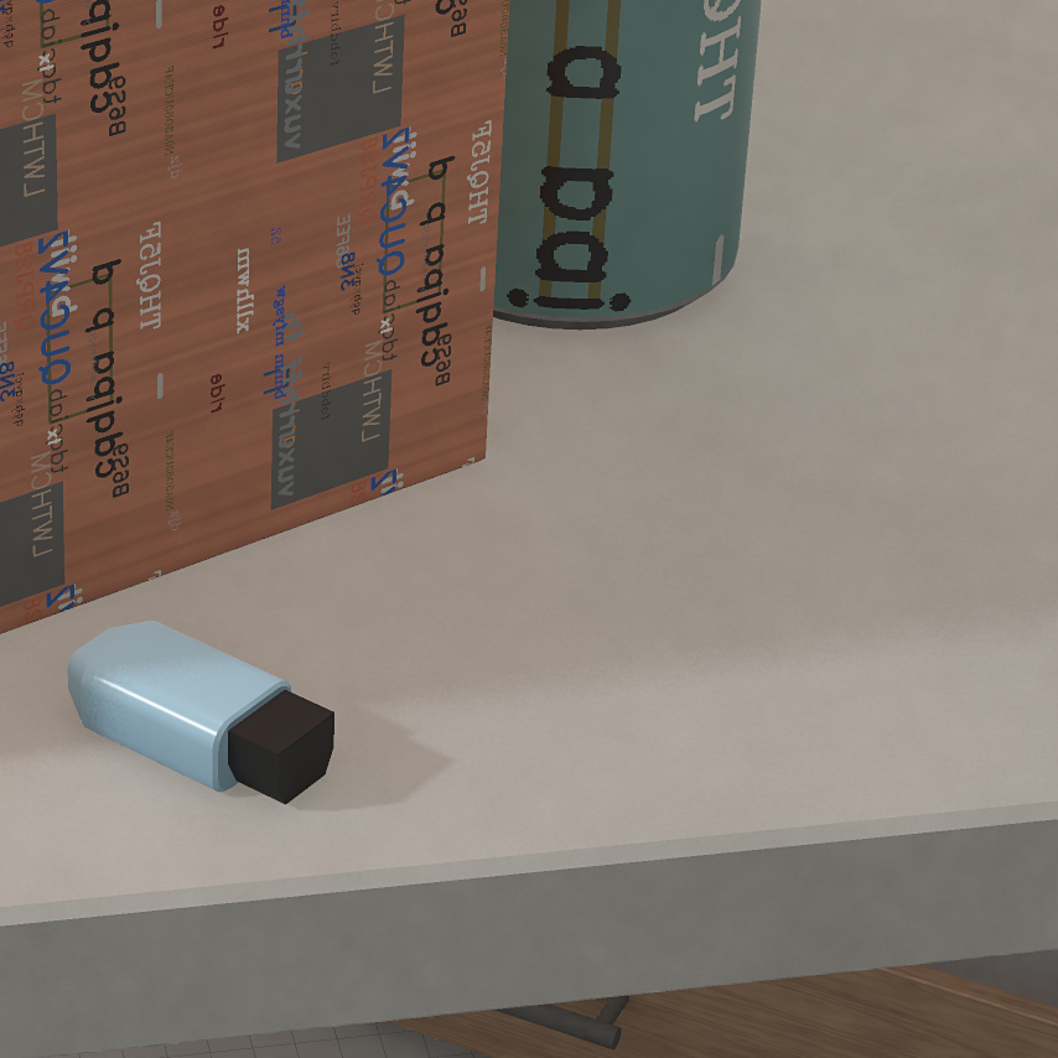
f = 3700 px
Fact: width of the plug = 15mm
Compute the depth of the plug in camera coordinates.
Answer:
About 415mm
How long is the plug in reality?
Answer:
About 33mm
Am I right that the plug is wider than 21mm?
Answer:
No
